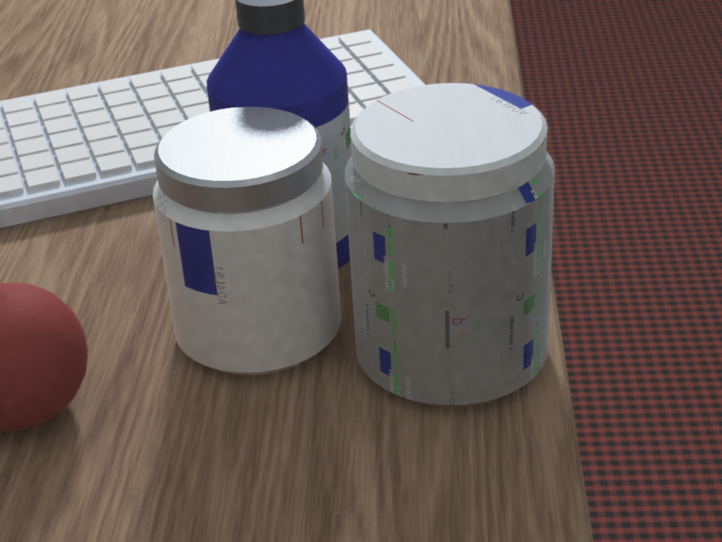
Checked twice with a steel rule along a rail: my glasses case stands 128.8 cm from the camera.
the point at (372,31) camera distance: 83.4 cm
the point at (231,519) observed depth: 48.6 cm
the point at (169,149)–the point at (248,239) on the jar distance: 5.2 cm
